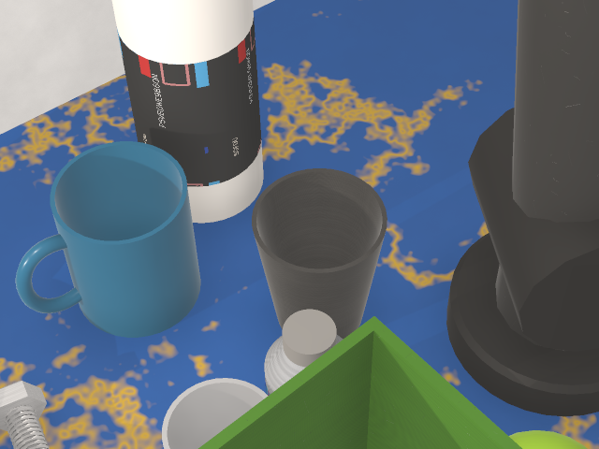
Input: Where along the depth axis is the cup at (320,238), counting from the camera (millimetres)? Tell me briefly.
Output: In camera coordinates, the cup at (320,238) has a depth of 759 mm.
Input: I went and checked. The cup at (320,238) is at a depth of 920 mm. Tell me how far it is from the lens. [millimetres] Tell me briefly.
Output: The distance between the lens and the cup at (320,238) is 920 mm.
